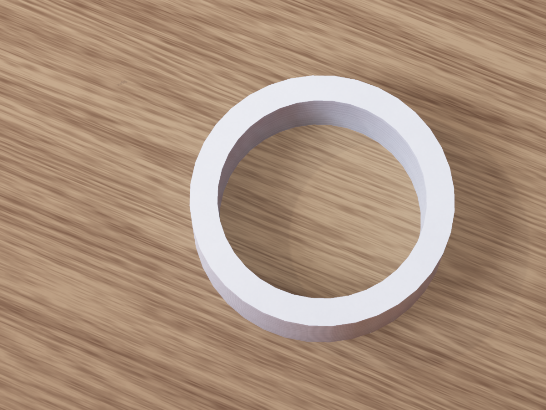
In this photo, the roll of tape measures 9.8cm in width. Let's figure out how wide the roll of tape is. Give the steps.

Physical size ≈ 9.8 cm (your figure)
There's nothing to calculate: the width is 9.8 cm.
